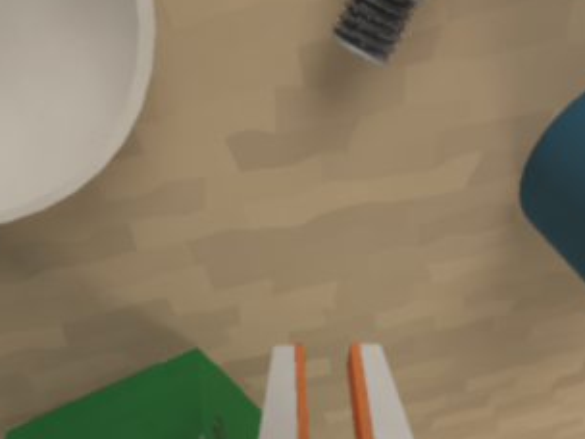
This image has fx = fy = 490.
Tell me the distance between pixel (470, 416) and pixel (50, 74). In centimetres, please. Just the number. 27.6
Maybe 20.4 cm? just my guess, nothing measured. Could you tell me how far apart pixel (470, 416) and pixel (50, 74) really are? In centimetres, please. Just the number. 27.6
